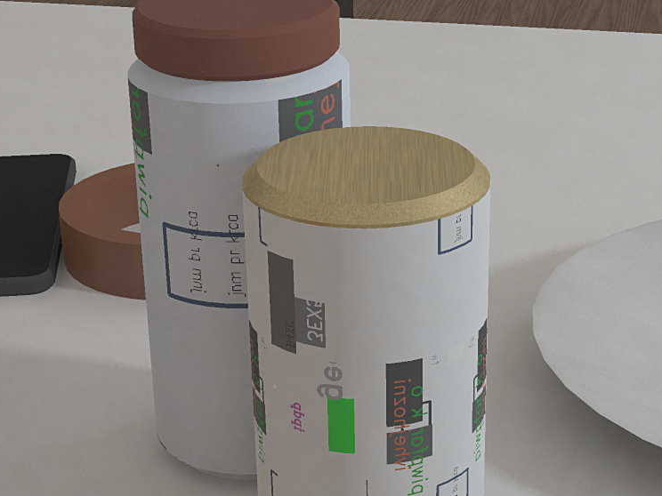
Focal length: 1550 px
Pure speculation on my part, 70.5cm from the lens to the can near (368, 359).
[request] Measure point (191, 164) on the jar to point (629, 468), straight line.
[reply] Approx. 17.3cm.
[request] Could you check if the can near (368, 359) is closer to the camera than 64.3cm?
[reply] Yes.
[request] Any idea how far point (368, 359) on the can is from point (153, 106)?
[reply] Approx. 10.6cm.
